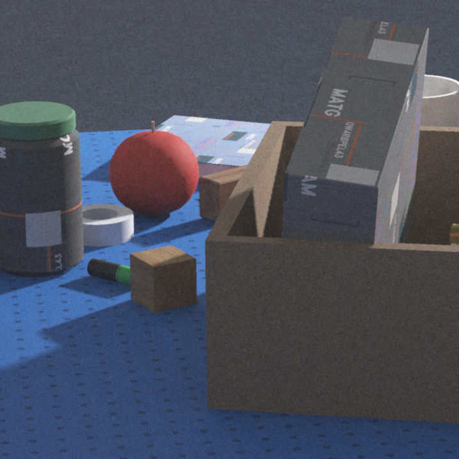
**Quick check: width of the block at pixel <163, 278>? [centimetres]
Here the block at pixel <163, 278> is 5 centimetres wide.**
5

